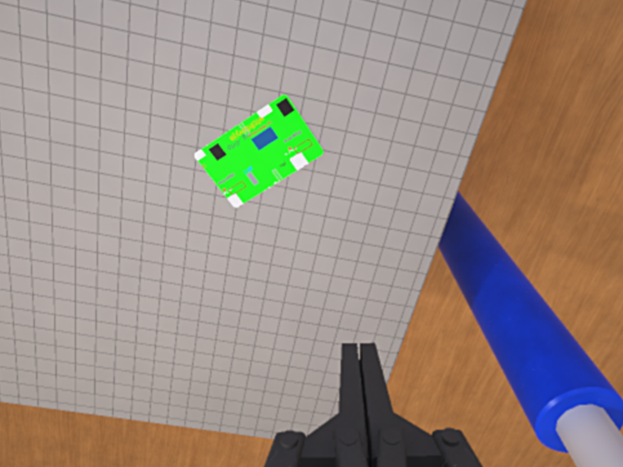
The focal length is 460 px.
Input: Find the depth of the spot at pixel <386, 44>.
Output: 315 millimeters
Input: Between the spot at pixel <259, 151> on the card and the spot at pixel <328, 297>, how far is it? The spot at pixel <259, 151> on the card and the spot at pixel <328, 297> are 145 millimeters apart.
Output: 145 millimeters
